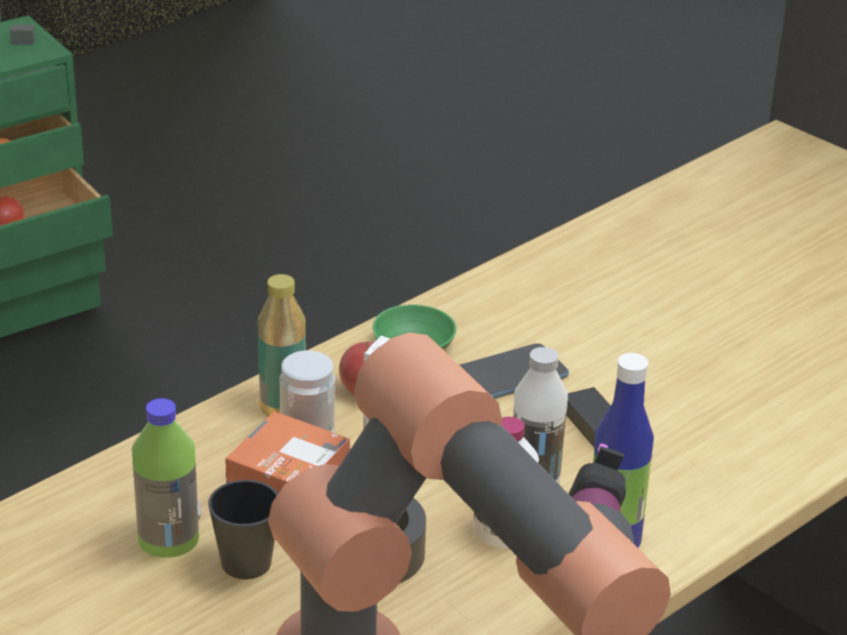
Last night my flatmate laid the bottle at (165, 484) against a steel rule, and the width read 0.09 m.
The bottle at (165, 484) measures 0.09 m across.
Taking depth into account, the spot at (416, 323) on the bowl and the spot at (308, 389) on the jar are 0.4 m apart.
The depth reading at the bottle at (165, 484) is 2.73 m.
